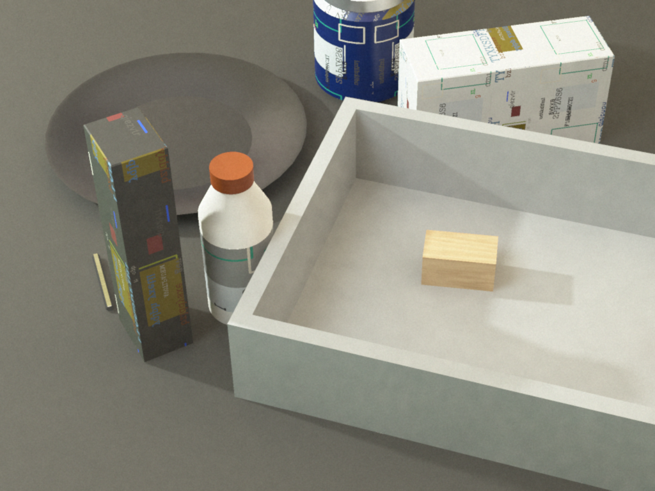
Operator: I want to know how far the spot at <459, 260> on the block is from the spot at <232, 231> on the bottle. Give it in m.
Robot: 0.178
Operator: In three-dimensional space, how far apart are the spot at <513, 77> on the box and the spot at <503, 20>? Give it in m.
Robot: 0.223
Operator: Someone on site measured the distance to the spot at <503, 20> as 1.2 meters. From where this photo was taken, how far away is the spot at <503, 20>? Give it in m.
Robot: 1.2
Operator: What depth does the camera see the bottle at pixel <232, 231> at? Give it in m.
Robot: 0.855
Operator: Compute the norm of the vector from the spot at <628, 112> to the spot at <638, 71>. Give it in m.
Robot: 0.064
